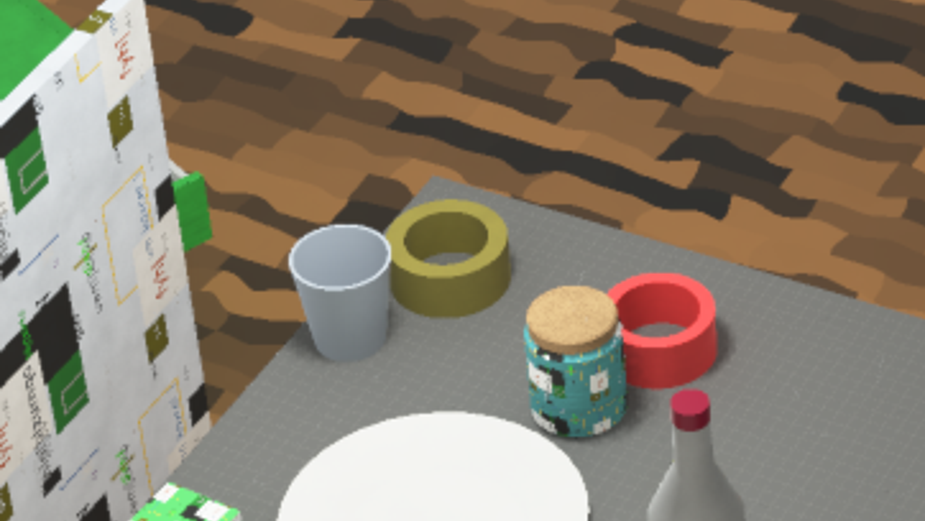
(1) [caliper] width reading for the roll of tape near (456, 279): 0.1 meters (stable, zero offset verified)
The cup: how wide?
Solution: 0.07 meters.
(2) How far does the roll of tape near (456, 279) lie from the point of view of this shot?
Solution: 3.41 meters.
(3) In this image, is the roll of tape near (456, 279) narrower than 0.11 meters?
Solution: Yes.
